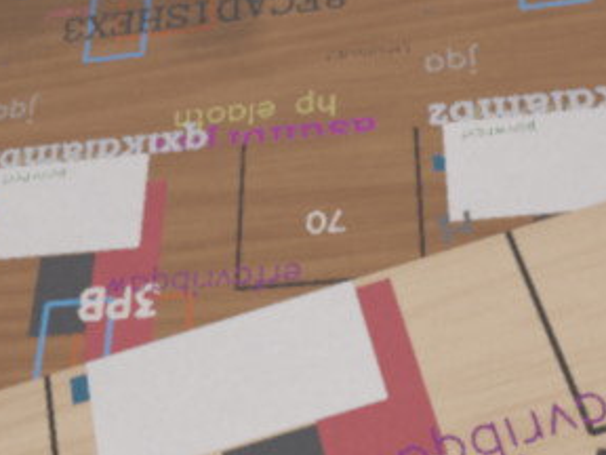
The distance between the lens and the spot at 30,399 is 37.5 cm.
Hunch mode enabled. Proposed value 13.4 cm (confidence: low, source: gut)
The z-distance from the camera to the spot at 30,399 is 37.5 cm.
